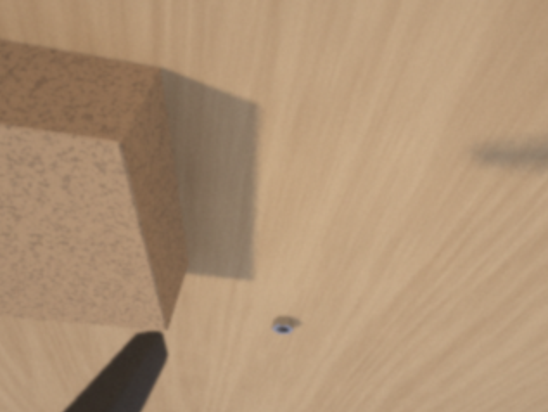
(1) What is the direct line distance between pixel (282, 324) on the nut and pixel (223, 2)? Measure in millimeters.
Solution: 214 mm
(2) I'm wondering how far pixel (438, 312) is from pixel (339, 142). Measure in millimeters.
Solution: 160 mm
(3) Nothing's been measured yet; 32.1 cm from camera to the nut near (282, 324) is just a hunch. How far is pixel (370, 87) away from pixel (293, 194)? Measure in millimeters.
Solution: 72 mm
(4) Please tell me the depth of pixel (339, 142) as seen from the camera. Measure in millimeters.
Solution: 198 mm
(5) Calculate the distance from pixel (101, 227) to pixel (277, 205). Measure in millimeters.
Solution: 78 mm
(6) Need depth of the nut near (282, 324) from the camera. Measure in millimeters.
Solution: 316 mm
